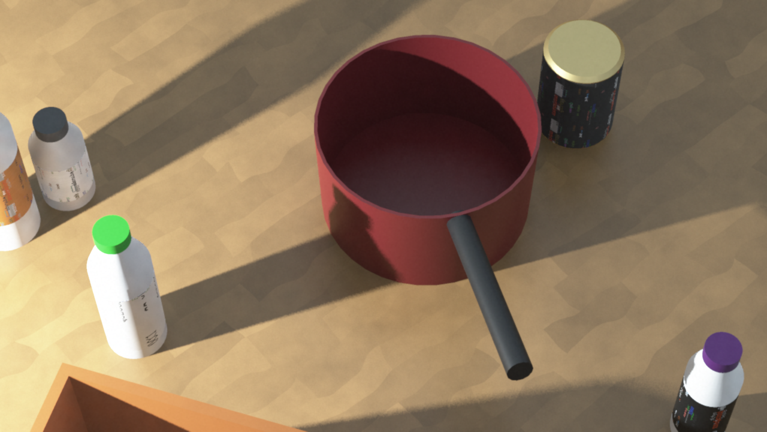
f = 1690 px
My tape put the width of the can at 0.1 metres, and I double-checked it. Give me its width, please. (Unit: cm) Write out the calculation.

Physical size = 10.0 cm (your figure)
Answer: 10.0 cm
